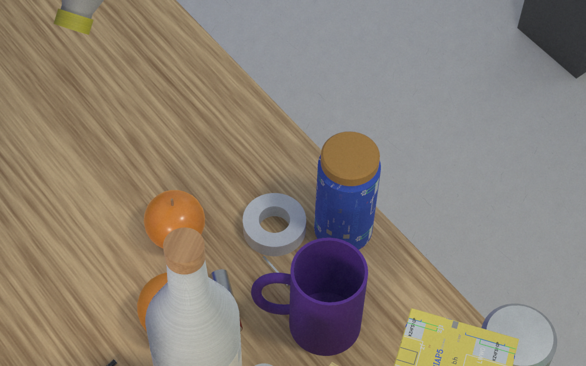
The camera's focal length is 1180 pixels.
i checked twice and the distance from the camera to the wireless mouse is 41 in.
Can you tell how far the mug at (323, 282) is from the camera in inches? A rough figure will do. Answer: 45 in
